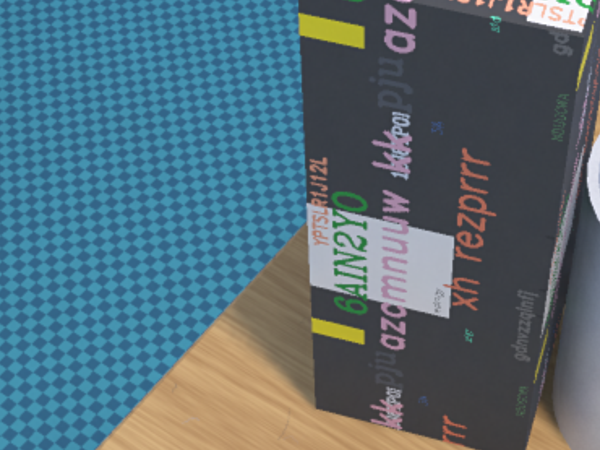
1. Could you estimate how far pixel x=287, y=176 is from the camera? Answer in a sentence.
Pixel x=287, y=176 has a depth from the camera of 59.6 inches.
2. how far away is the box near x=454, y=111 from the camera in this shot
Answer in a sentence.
Measured from the camera, the box near x=454, y=111 is 16 inches away.
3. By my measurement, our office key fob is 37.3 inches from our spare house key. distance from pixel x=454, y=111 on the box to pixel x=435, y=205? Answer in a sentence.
The Euclidean distance from pixel x=454, y=111 on the box to pixel x=435, y=205 measures 1.5 inches.
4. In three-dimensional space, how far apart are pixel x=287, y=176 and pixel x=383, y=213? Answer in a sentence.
The straight-line distance between pixel x=287, y=176 and pixel x=383, y=213 is 42.1 inches.
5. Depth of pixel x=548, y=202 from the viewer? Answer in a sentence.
Pixel x=548, y=202 is at a depth of 16.6 inches.
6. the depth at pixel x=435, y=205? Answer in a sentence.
Pixel x=435, y=205 has a depth from the camera of 17.2 inches.
